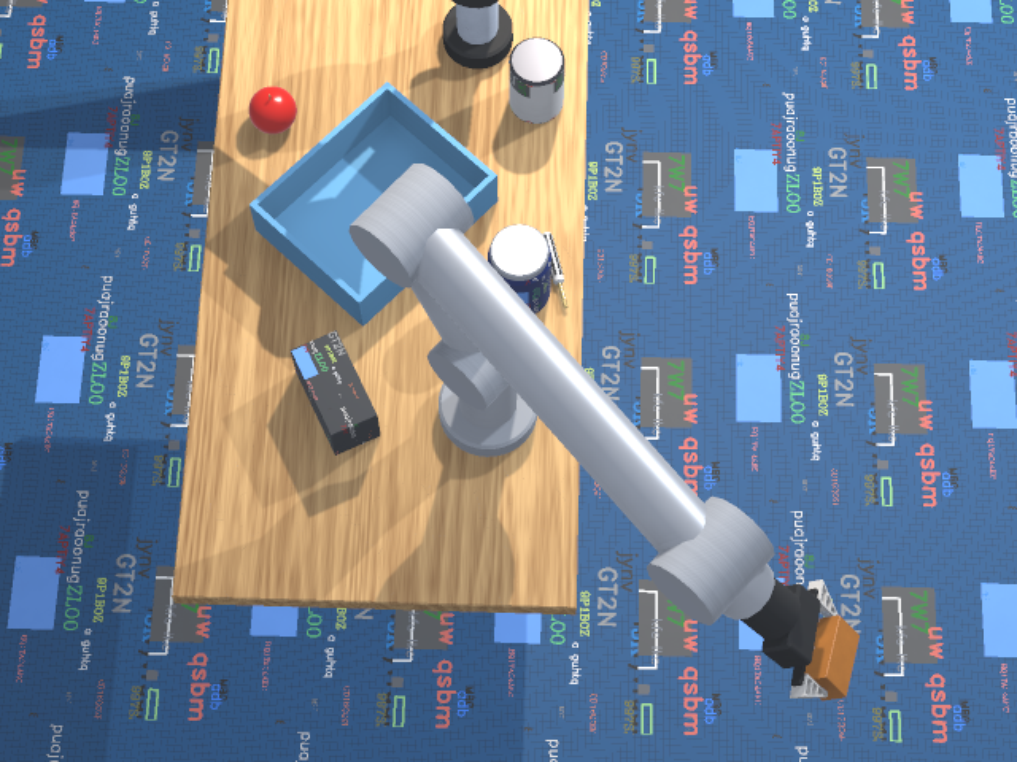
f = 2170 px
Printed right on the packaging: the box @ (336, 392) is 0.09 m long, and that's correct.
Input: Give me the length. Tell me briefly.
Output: The longest visible dimension of the box @ (336, 392) is 0.09 m.
